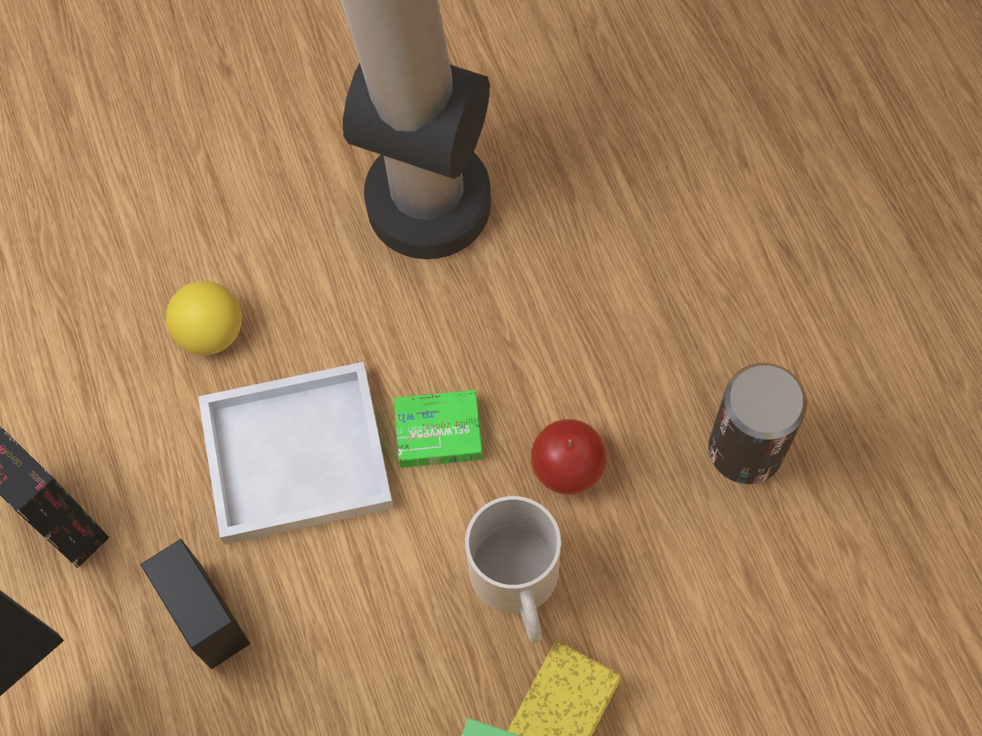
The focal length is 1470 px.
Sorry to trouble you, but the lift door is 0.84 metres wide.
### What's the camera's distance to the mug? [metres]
1.25 metres

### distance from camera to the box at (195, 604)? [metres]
1.16 metres

